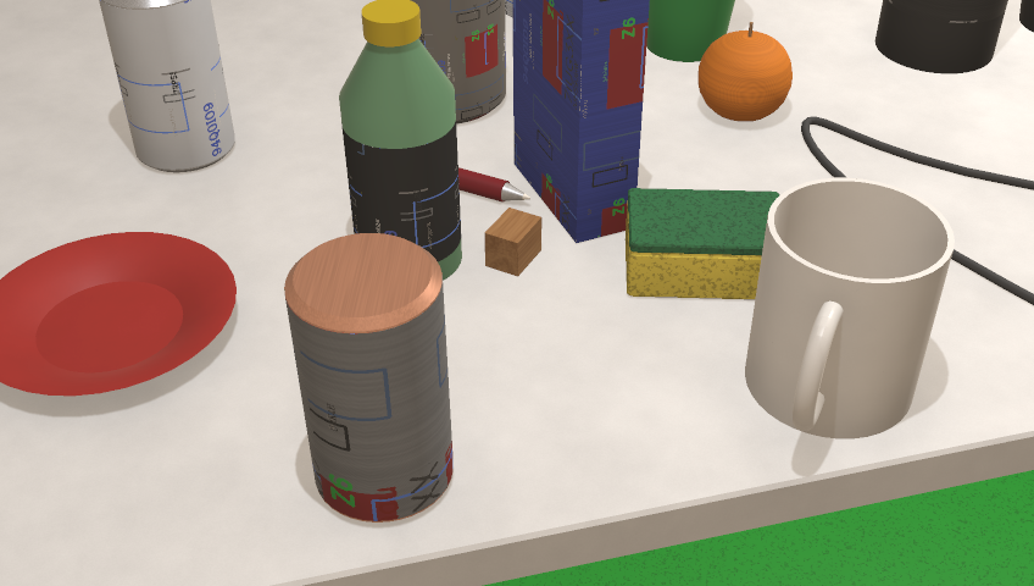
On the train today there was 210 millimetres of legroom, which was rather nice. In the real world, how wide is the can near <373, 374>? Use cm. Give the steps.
Distance ≈ 51.2 cm
Edges: (299, 383), (446, 371)
Apparent span = √((446 − 299)² + (383 − 371)²) = 147 px
Focal length ≈ 1190 px
Real span = distance × apparent span / focal length = 51.2 × 147 / 1190 = 6.3 cm
